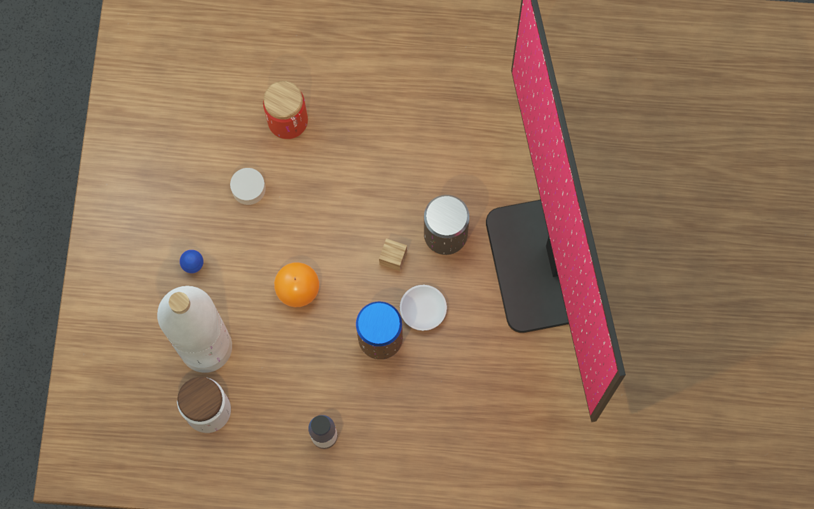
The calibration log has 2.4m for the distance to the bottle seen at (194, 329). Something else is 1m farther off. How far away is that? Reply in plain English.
Going by the figure you gave, it's 3.4m.
